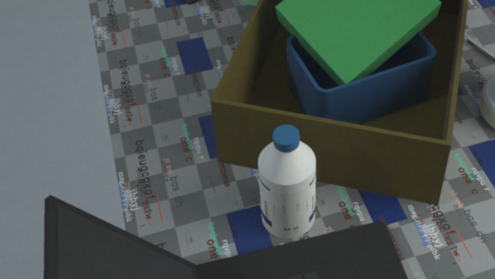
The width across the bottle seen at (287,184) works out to 64 mm.
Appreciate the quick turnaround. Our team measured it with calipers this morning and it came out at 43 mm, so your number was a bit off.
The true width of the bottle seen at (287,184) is 43 mm.
